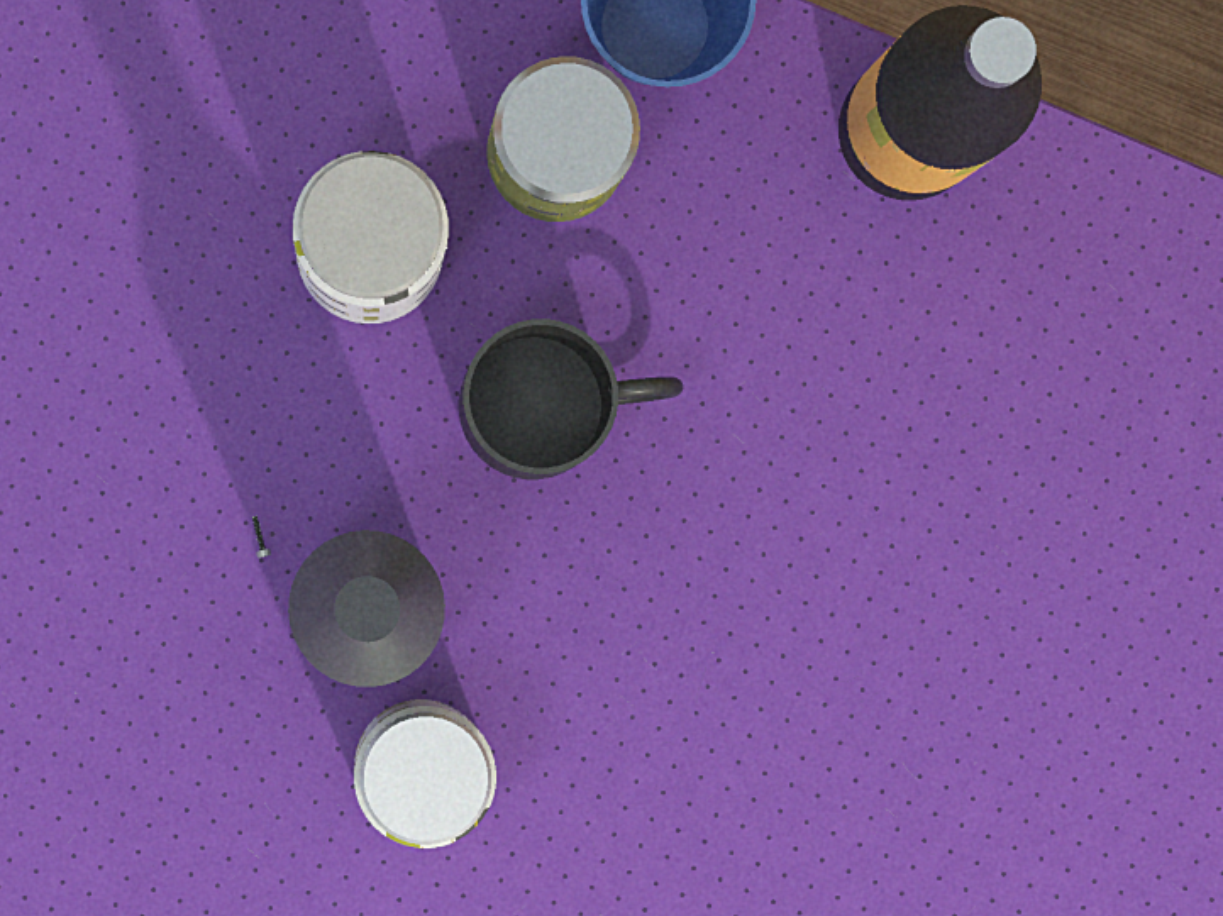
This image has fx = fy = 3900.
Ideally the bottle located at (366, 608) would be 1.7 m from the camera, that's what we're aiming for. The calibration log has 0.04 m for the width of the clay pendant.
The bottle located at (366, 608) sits 1.77 m from the camera.
